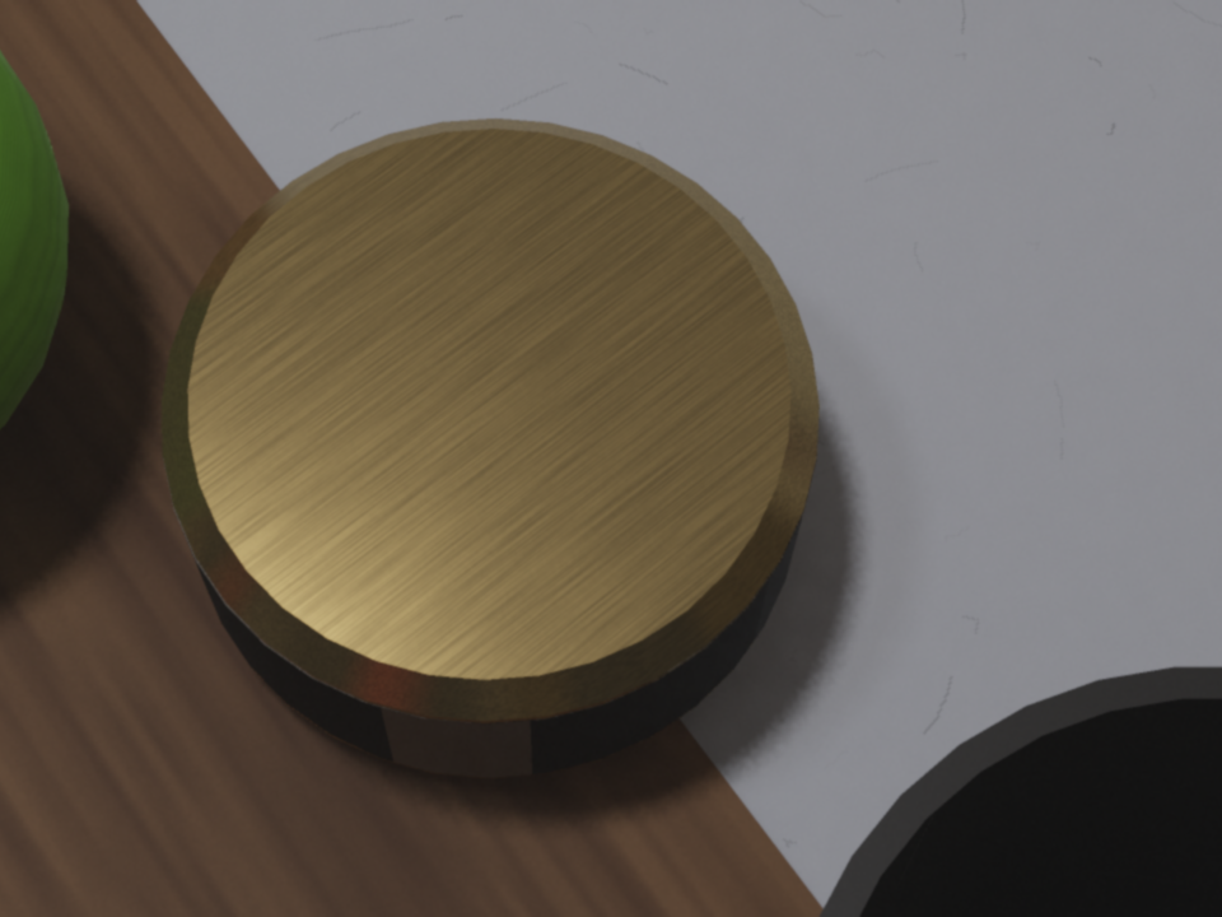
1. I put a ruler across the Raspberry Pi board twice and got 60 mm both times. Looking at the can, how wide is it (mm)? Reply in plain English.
The true width of the can is 83 mm.
